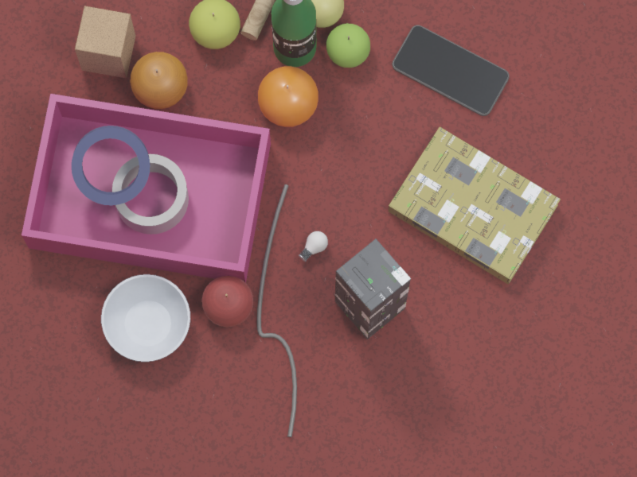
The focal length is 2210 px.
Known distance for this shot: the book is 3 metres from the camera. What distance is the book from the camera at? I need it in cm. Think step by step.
Distance = 300.0 cm (from the question)
No estimate is needed, so the answer is 300.0 cm.
